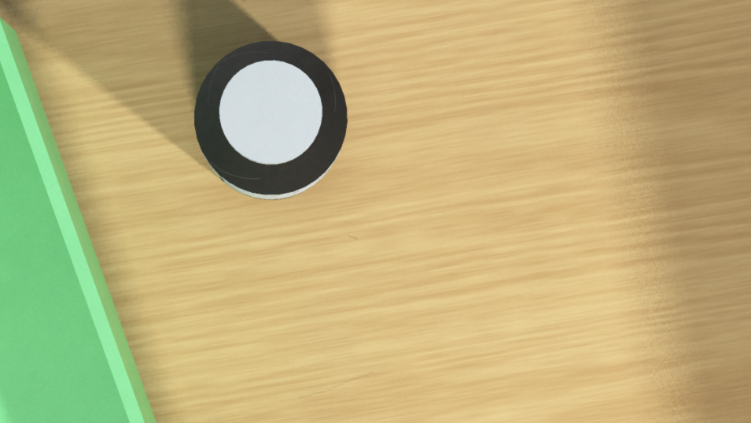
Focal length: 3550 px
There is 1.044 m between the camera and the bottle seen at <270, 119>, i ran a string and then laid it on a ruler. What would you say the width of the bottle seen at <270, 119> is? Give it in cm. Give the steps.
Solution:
Depth ≈ 104.4 cm (your figure)
Opposite edges: (206, 158), (336, 80)
Span in the image = √((336 - 206)² + (158 - 80)²) = 152 px
True span = depth × span in the image / focal length = 104.4 × 152 / 3550 = 4.5 cm
